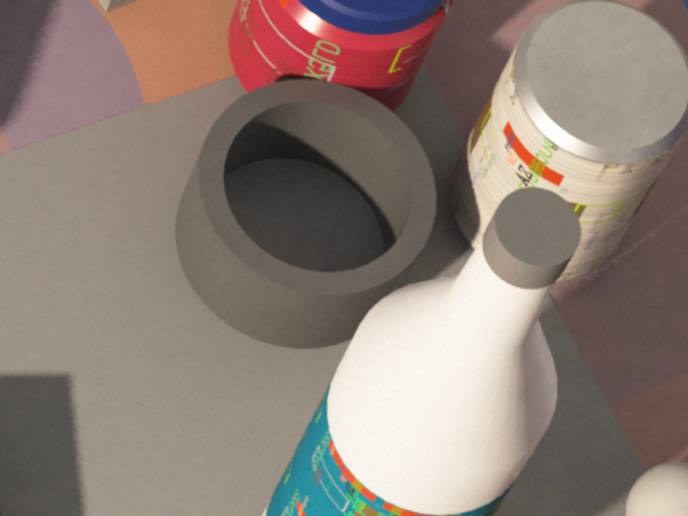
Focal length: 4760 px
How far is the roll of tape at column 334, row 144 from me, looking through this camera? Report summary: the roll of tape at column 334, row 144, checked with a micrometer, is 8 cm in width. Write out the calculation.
Actual size = 8.0 cm (from the question)
Edges: (197, 160), (412, 268)
Apparent size = sqrt((412 - 197)**2 + (268 - 160)**2) = 241 px
Depth = focal length * actual size / apparent size = 4760 * 8.0 / 241 = 158.0 cm
